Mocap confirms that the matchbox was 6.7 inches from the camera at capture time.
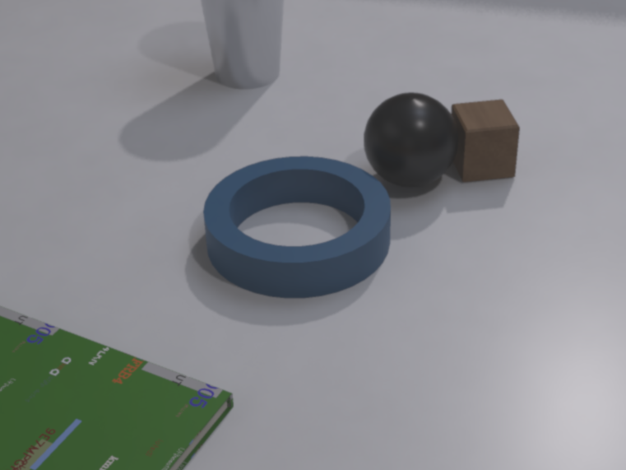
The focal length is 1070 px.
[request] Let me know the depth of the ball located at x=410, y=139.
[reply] About 24.2 inches from the camera.
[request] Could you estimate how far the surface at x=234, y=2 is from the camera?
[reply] It's about 28.1 inches away.
